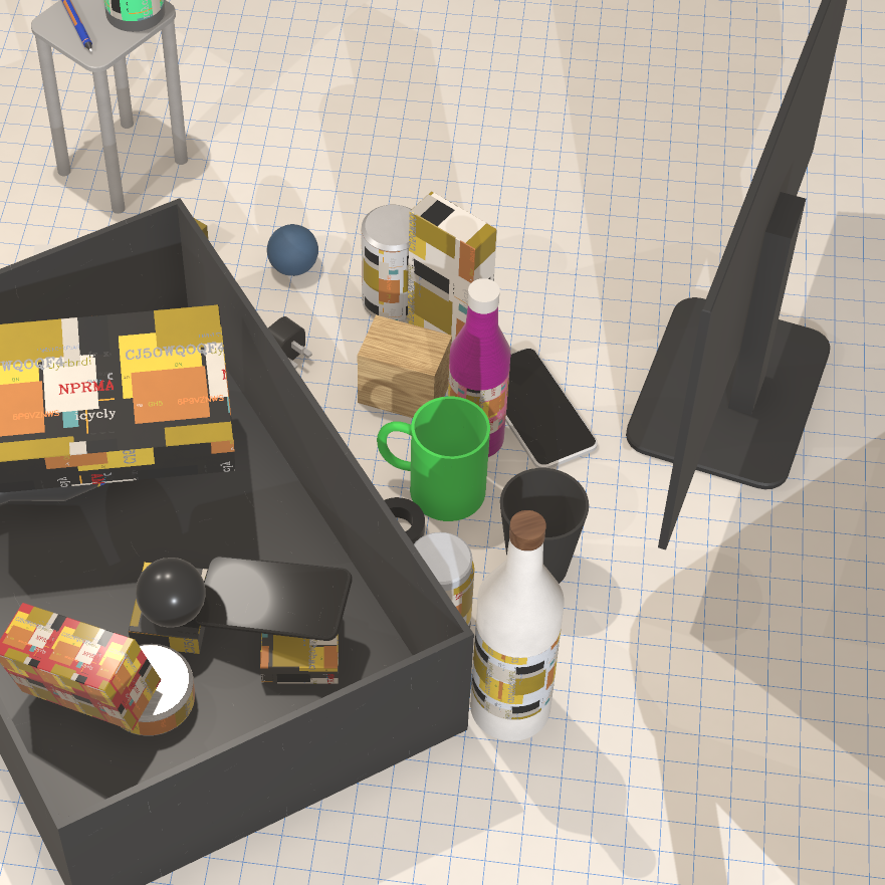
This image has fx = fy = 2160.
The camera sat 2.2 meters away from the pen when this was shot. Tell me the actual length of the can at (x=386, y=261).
0.12 meters

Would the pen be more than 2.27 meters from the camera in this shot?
no

